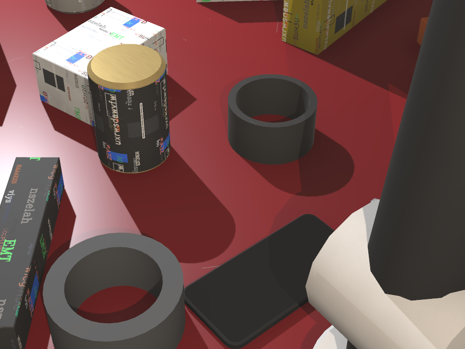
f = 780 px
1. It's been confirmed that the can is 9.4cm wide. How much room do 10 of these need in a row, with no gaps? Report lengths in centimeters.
94 centimetres
